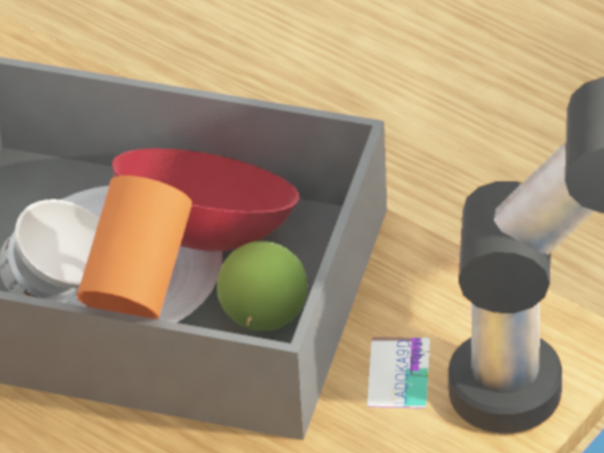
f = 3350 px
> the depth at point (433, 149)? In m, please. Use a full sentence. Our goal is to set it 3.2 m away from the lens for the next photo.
The camera is separated from point (433, 149) by 4.3 m.
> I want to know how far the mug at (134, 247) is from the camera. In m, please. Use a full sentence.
Relative to the camera, the mug at (134, 247) sits at a depth of 3 m.
